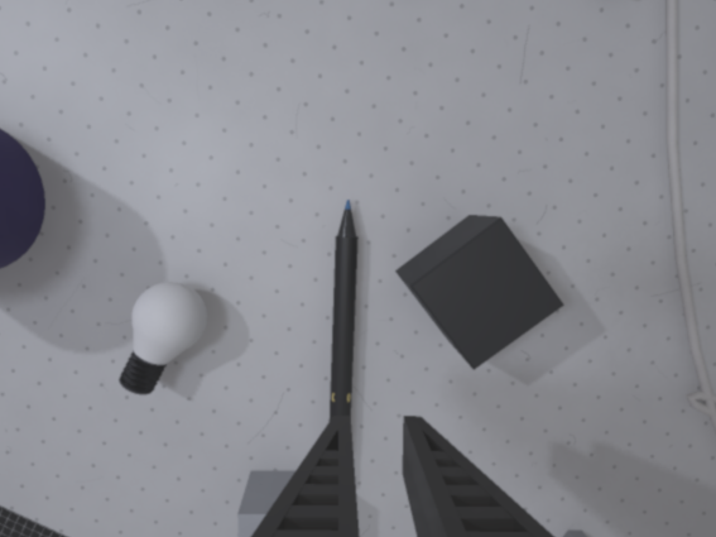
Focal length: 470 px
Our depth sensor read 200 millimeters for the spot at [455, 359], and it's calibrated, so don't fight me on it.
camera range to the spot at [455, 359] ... 200 millimeters
